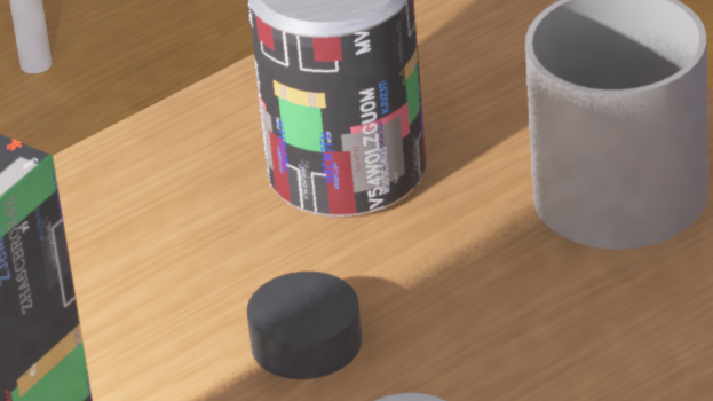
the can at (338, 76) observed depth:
5 ft
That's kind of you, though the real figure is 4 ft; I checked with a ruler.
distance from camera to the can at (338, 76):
4 ft
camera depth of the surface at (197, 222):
4 ft
